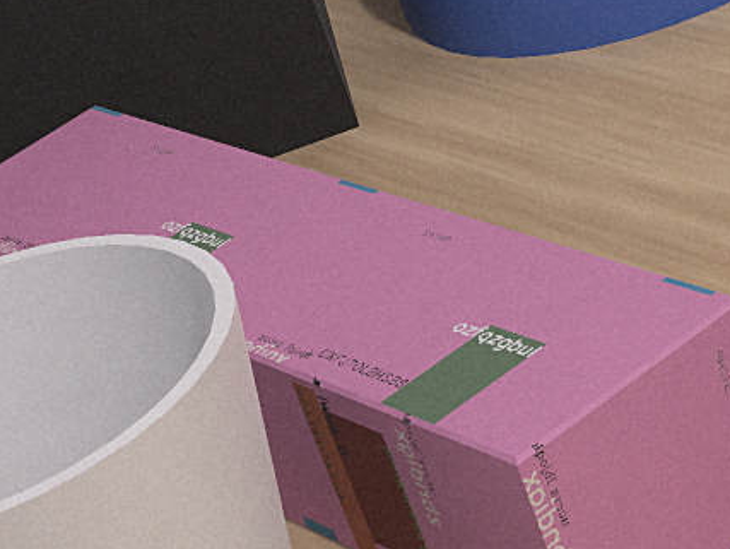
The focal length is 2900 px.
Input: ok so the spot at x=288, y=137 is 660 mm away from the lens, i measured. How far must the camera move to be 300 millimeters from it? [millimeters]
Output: 360 millimeters
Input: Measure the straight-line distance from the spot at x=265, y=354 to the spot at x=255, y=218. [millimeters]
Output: 54 millimeters
